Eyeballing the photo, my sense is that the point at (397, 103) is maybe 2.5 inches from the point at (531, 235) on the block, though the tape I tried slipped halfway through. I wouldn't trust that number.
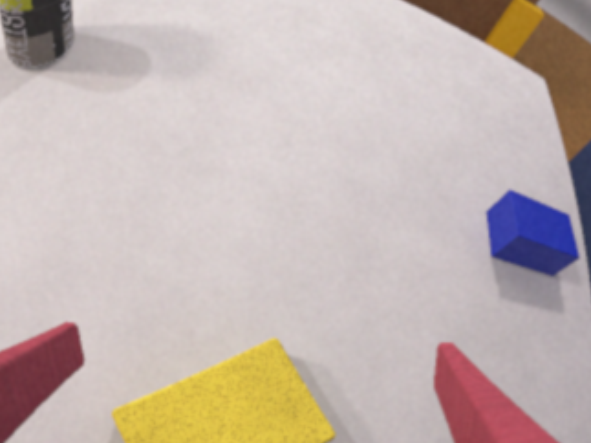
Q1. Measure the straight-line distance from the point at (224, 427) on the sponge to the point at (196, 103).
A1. It comes to 10.5 inches.

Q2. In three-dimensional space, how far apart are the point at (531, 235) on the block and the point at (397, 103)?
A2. Close to 8.1 inches.

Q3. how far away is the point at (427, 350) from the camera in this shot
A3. About 11.2 inches from the camera.

